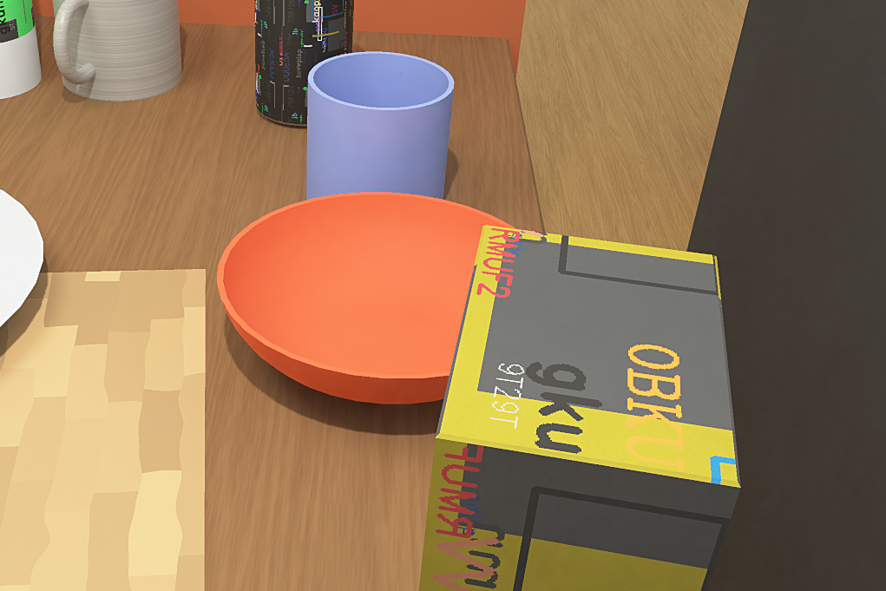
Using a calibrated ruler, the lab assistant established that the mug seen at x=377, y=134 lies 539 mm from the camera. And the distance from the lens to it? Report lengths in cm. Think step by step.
Depth = 53.9 cm (given)
So the depth is 53.9 cm.
